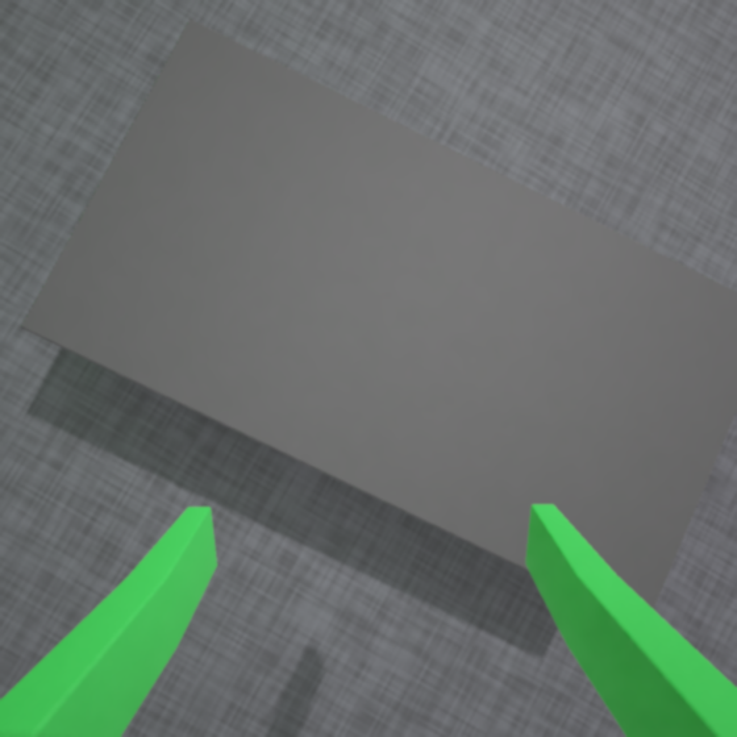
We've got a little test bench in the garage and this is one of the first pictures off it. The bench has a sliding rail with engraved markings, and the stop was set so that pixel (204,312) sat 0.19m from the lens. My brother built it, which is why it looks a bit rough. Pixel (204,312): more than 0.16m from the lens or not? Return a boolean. True
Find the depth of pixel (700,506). 0.25m.
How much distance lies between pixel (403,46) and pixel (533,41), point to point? 0.08m.
